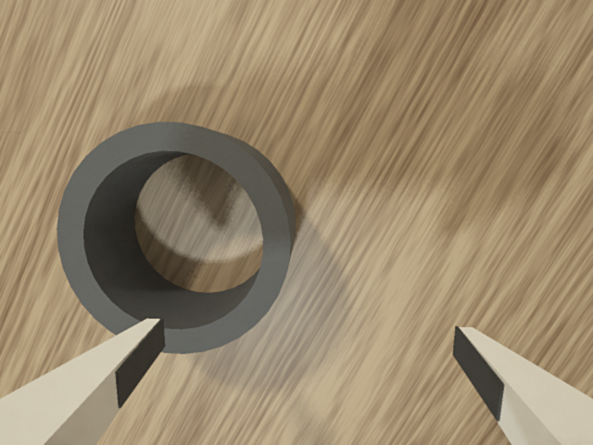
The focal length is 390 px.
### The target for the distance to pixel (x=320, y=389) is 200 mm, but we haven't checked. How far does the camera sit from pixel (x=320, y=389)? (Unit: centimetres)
22.3

